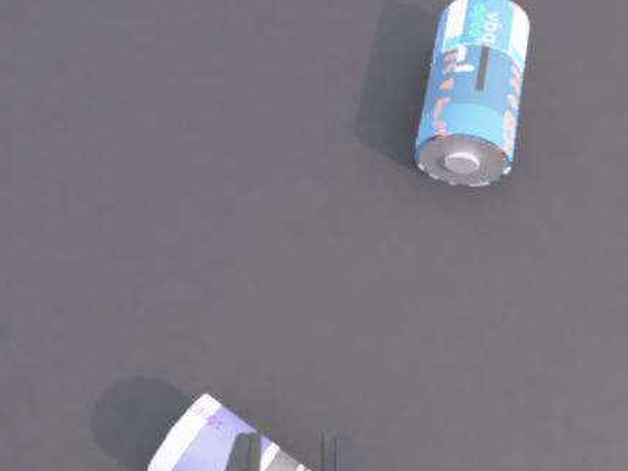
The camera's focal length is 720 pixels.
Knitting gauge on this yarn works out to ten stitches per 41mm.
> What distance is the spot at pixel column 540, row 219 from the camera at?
about 263mm
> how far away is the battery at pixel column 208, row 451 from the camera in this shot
about 190mm
